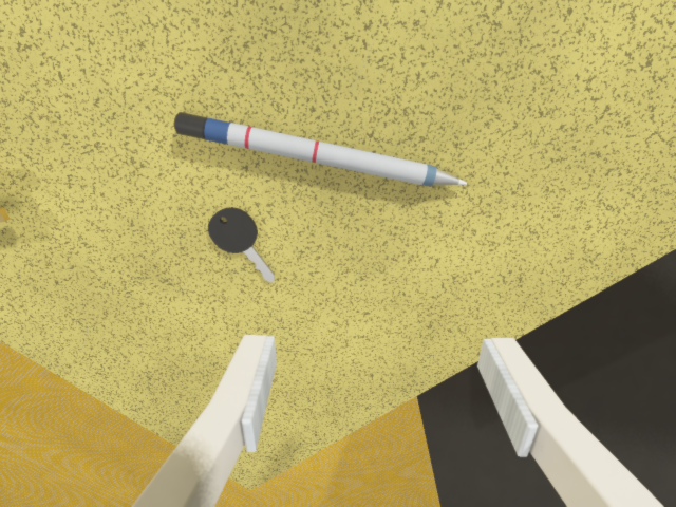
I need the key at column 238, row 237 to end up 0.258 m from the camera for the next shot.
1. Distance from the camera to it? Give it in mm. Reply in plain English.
Seen from the camera, the key at column 238, row 237 lies at a depth of 197 mm.
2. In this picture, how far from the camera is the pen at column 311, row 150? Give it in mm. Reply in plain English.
The pen at column 311, row 150 sits 169 mm from the camera.
